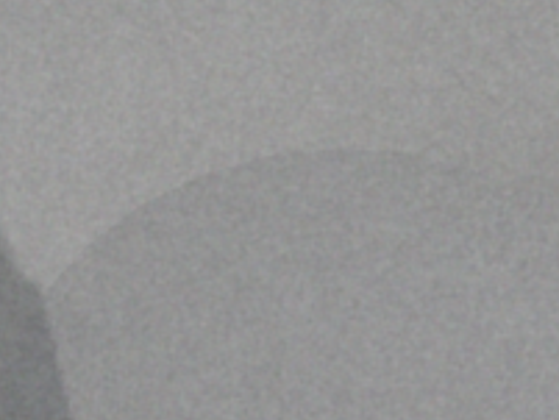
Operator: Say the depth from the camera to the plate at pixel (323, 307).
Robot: about 11.5 centimeters
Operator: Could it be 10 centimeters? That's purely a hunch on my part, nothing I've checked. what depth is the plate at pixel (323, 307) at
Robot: about 11.5 centimeters
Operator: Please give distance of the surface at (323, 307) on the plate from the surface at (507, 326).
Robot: about 1.9 centimeters
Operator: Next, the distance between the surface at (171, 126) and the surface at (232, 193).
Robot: about 0.9 centimeters
